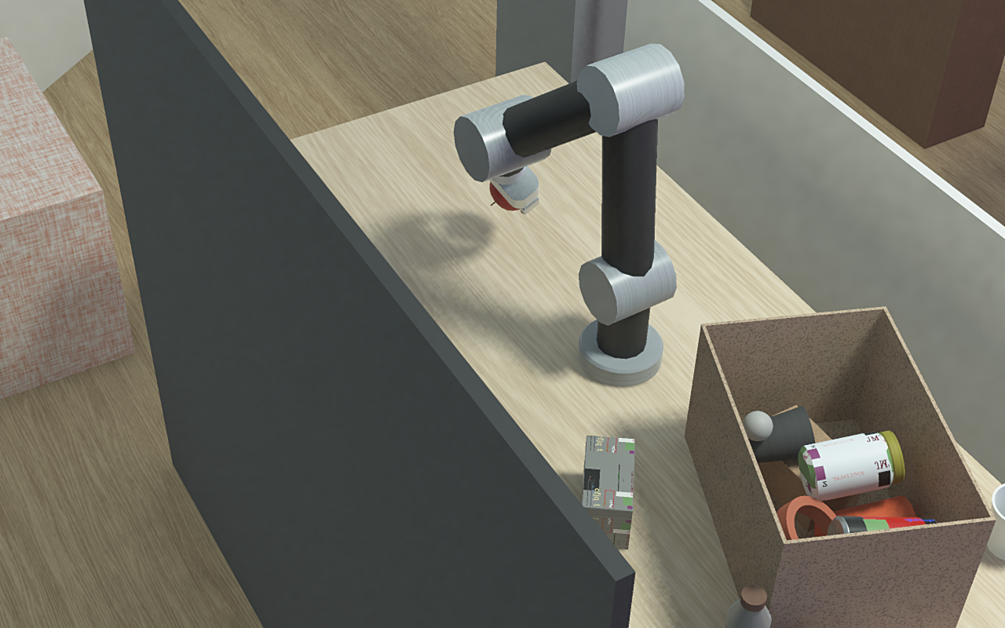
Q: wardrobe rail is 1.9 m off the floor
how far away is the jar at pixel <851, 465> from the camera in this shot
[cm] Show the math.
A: Physical size ≈ 12.8 cm
Edge pixels: (801, 475), (901, 455)
Apparent size = sqrt((901 - 801)^2 + (475 - 455)^2) = 102 px
Focal length ≈ 1490 px
Depth = focal length * physical size / apparent size = 1490 * 12.8 / 102 = 187.0 cm
